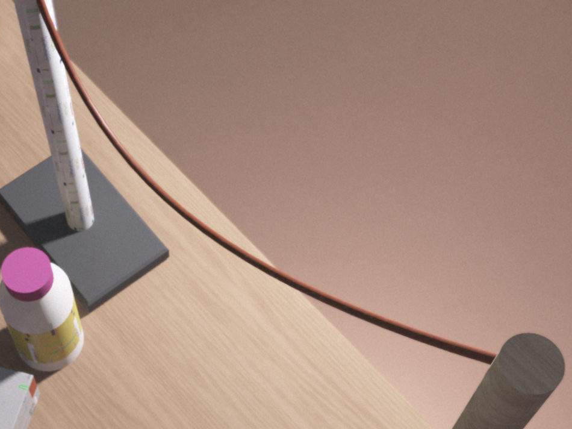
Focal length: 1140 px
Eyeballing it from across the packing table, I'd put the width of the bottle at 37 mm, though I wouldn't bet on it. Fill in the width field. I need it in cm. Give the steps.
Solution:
Depth ≈ 70.5 cm
Edge pixels: (4, 319), (73, 298)
Size in pixels = √((73 − 4)² + (319 − 298)²) = 72 px
Actual size = depth × size in pixels ÷ focal length = 70.5 × 72 ÷ 1140 = 4.5 cm
